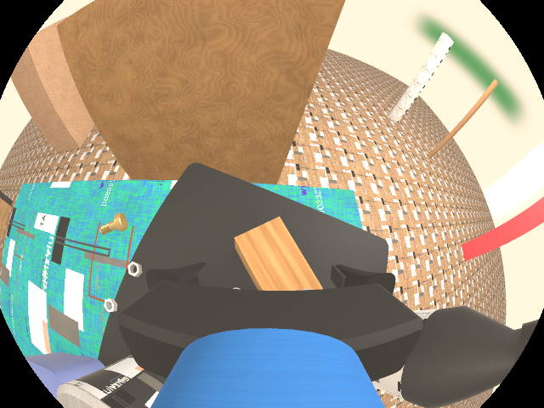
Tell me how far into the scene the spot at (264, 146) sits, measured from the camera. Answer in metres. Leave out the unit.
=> 0.578
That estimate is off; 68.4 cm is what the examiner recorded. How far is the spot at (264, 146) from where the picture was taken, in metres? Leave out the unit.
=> 0.684
